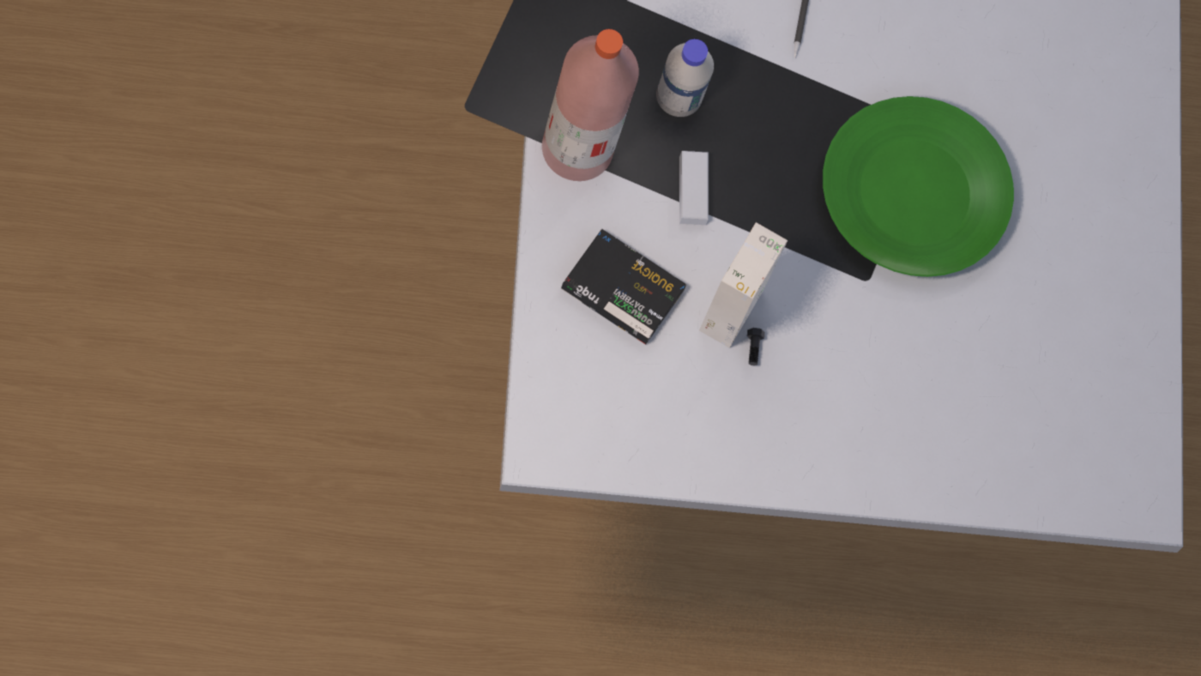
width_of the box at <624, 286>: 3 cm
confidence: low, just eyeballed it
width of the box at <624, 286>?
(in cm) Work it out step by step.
Distance ~ 397.5 cm
Edge pixels: (581, 258), (666, 314)
Size in the image = sqrt((666 - 581)**2 + (314 - 258)**2) = 102 px
Focal length ~ 3310 px
Actual size = distance * size in the image / focal length = 397.5 * 102 / 3310 = 12.2 cm
